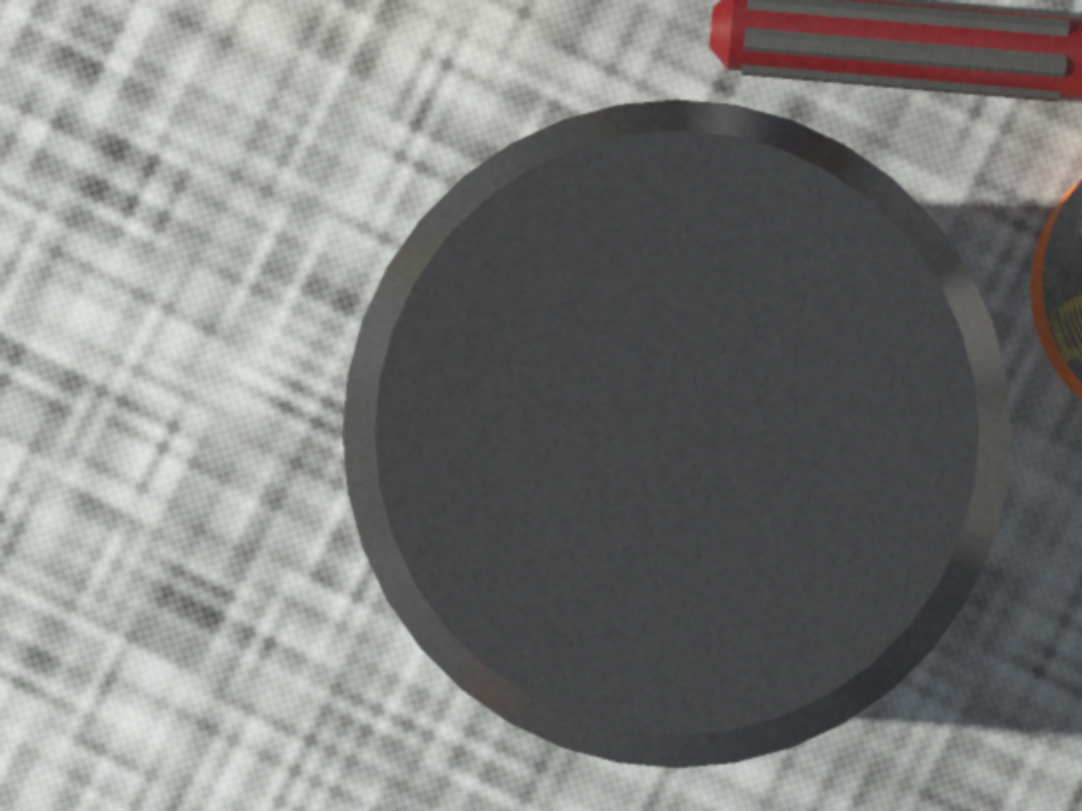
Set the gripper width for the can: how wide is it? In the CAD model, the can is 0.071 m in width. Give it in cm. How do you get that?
Actual size ~ 7.1 cm (your figure)
Answer: 7.1 cm
